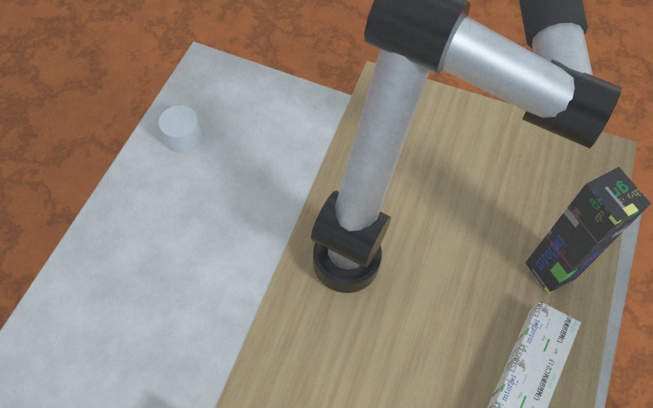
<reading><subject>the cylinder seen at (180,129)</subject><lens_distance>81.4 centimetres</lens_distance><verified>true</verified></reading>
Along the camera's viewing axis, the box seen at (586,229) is 64.1 centimetres out.
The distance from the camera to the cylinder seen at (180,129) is 81.4 centimetres.
